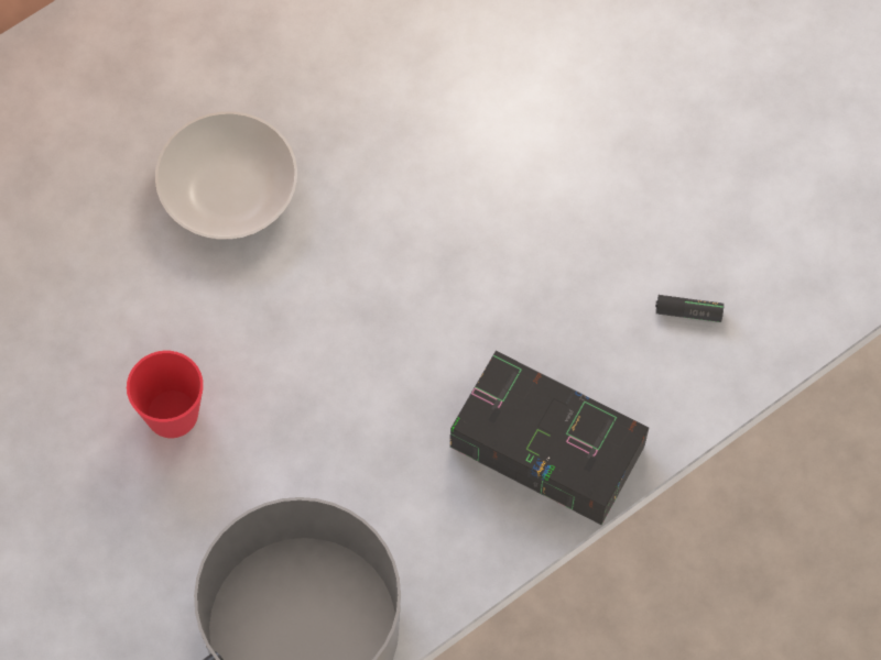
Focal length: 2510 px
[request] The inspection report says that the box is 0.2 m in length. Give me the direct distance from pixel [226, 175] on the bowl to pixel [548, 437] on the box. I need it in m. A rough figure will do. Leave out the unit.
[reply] 0.5
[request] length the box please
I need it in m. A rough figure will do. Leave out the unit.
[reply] 0.2
